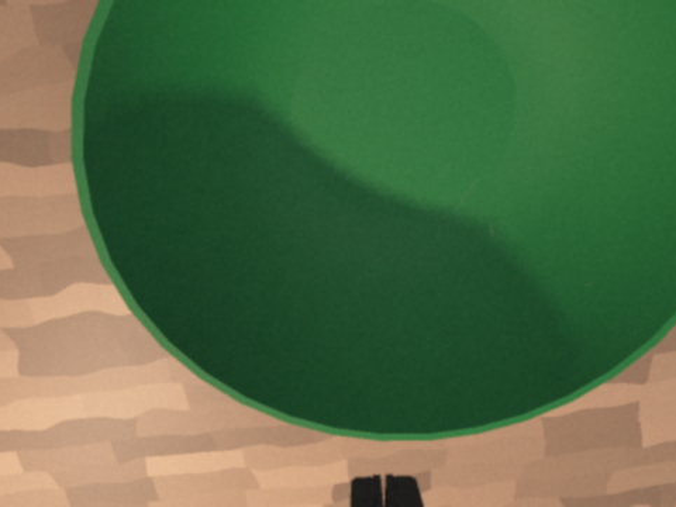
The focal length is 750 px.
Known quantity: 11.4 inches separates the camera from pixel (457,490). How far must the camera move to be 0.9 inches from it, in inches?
10.5 inches
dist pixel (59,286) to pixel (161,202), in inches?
about 2.7 inches
